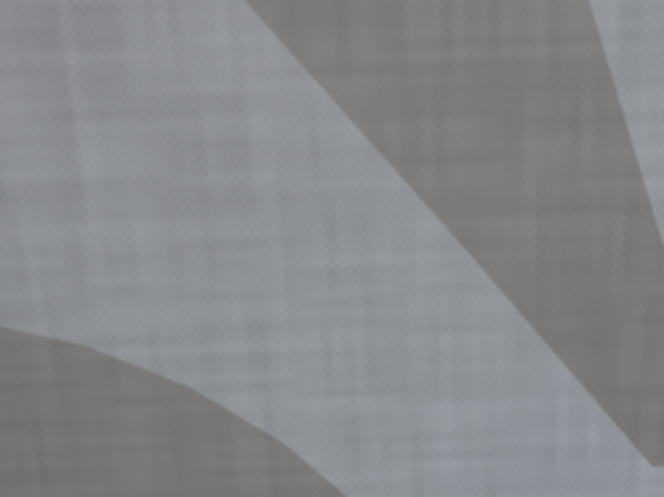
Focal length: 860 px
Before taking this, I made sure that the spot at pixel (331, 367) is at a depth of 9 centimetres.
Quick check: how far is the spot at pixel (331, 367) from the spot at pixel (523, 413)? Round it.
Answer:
Going straight from the spot at pixel (331, 367) to the spot at pixel (523, 413) covers 2 centimetres.
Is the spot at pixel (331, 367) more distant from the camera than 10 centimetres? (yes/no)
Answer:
no
